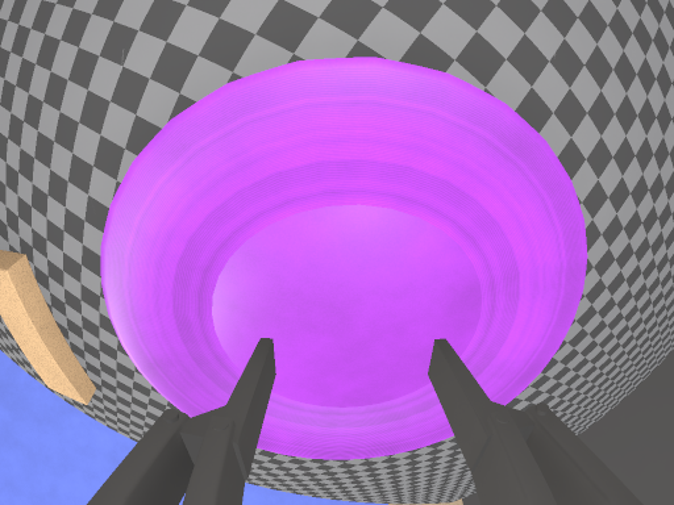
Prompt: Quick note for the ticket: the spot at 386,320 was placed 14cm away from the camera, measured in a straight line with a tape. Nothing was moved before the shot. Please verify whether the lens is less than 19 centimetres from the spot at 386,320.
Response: Yep

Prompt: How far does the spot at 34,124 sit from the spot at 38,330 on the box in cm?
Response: 14.3 centimetres

